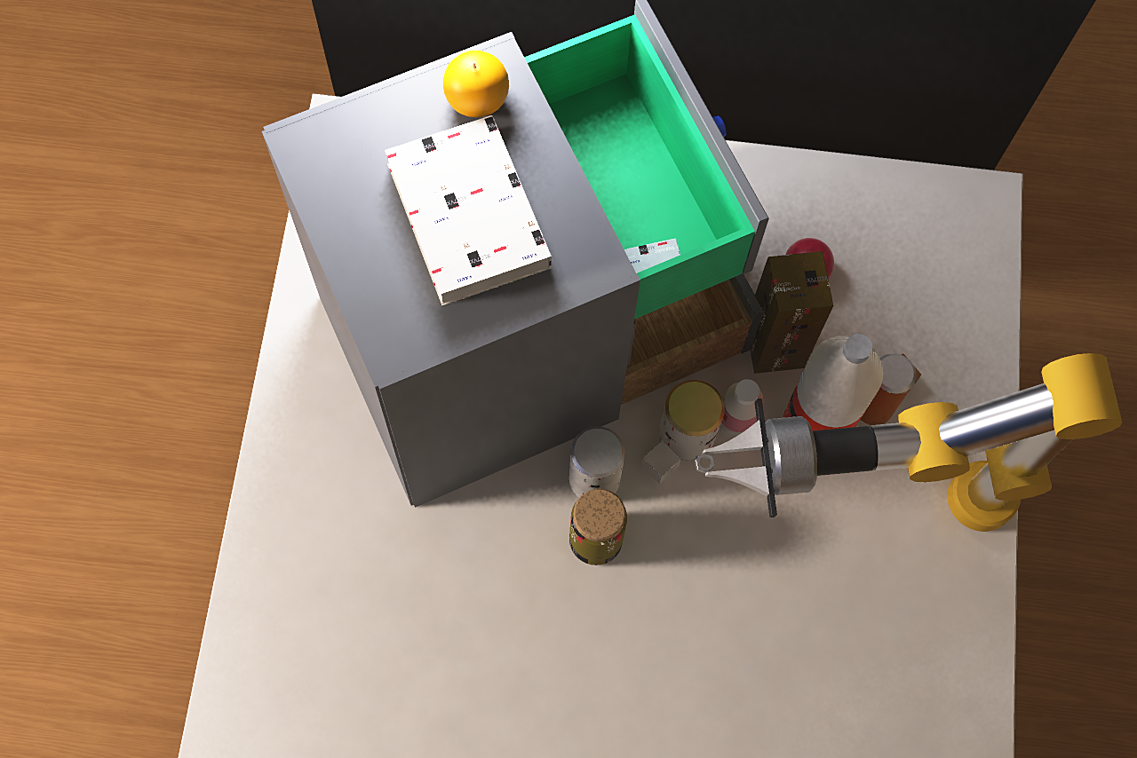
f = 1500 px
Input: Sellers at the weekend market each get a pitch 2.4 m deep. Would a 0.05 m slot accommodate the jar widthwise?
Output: Nope.
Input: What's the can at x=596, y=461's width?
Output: 0.06 m.
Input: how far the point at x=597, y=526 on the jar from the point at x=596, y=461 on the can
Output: 0.09 m.
